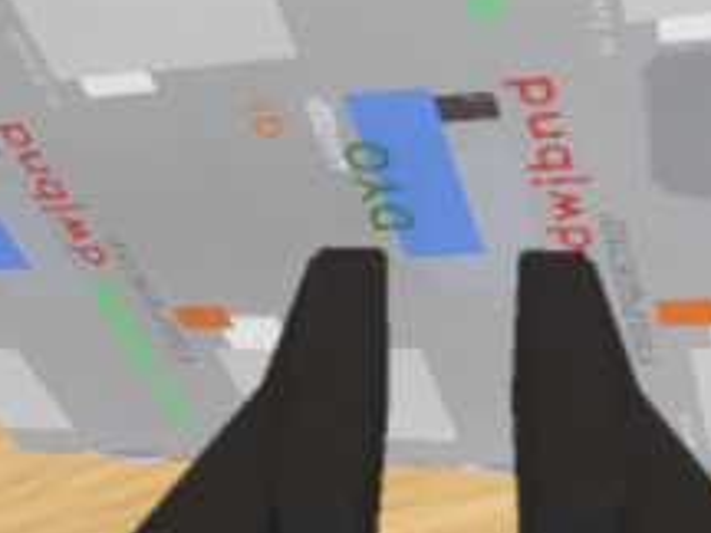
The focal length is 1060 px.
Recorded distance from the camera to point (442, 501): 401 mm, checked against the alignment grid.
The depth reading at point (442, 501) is 401 mm.
